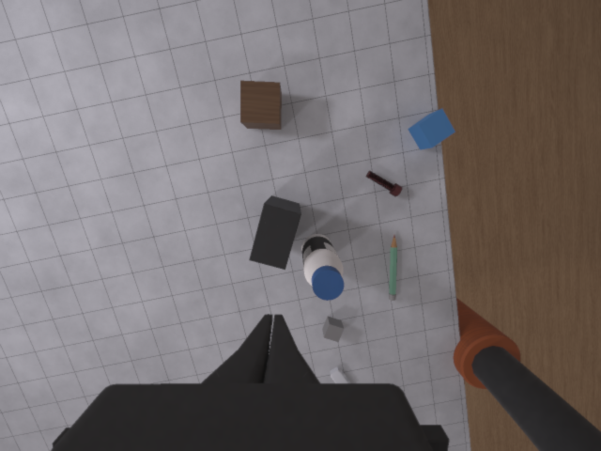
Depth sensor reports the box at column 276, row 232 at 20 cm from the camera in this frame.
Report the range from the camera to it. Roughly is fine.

That's given as 20 cm.

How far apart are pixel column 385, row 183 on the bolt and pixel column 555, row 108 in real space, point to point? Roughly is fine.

It comes to 106 cm.

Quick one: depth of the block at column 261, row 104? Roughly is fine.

The camera is 22 cm from the block at column 261, row 104.

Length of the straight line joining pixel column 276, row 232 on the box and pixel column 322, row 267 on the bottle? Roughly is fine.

It comes to 4 cm.

